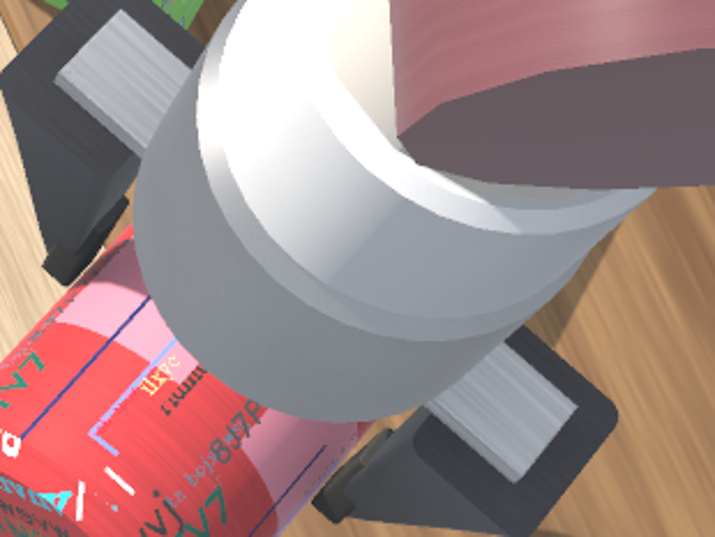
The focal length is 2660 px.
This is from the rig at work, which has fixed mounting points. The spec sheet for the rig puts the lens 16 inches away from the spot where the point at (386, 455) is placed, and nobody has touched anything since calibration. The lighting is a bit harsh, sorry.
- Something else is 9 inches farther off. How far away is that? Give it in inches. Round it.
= 25
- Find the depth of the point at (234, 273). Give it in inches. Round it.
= 14
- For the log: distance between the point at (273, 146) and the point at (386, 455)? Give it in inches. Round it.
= 4
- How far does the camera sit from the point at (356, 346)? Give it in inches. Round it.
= 14
